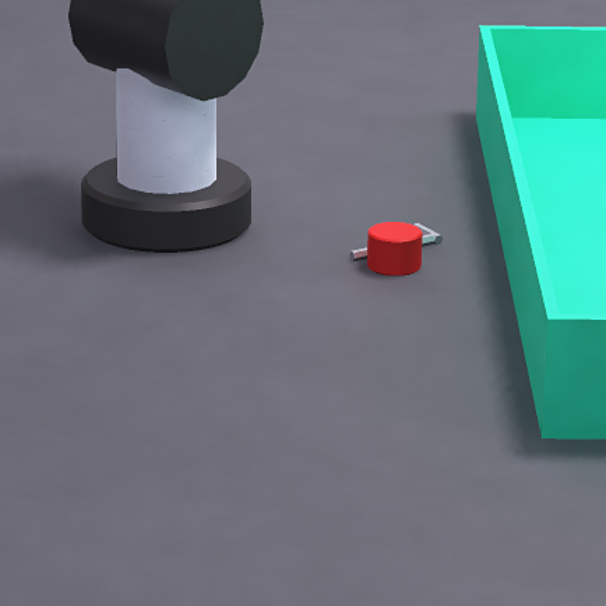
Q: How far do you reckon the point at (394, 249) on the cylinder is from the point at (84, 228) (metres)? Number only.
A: 0.23
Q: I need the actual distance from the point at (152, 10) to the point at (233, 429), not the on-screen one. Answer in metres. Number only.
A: 0.34
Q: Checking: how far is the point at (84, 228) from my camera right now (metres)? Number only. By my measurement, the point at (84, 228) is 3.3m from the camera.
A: 3.3
